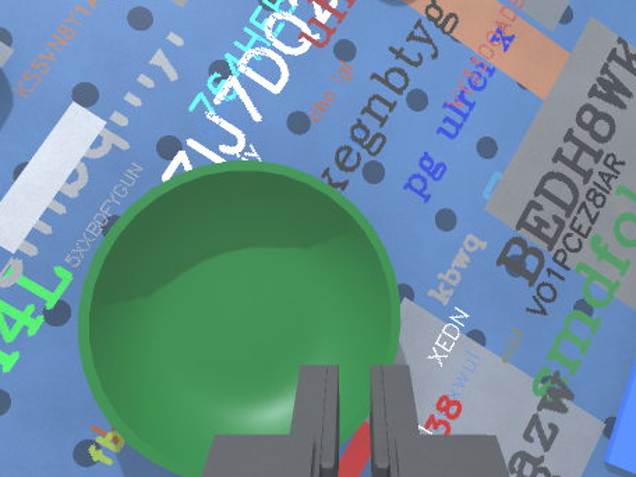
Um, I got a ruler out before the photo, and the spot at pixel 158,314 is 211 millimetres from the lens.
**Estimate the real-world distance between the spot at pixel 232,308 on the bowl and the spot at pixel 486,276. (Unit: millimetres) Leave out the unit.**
89

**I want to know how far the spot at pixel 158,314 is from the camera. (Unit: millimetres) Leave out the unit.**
211

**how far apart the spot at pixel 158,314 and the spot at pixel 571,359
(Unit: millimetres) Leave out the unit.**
144

